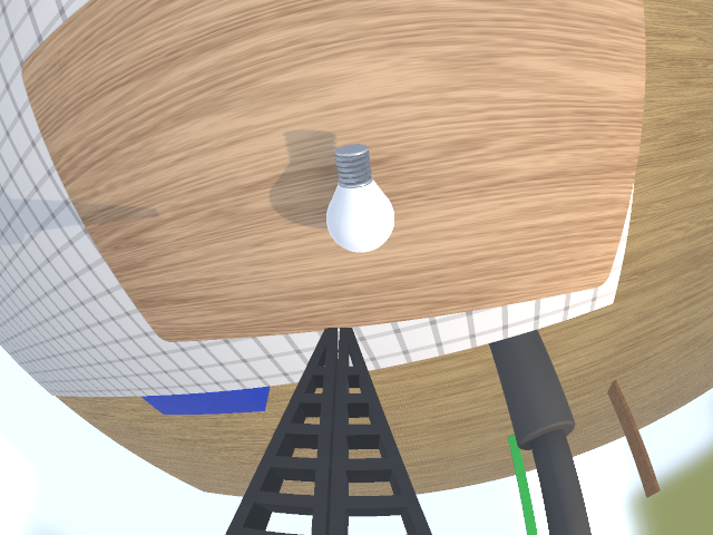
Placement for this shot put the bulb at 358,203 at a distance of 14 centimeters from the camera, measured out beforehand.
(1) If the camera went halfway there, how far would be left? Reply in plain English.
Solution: That comes to 7 centimeters.
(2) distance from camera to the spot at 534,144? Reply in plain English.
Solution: The depth is 14 centimeters.
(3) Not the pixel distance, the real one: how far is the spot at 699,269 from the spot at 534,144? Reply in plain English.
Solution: 215 centimeters
